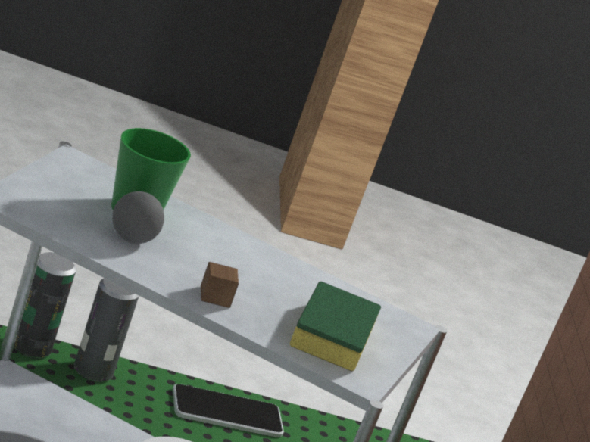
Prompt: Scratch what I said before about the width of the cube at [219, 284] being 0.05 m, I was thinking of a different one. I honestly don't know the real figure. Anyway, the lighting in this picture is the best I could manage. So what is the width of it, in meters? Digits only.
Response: 0.04

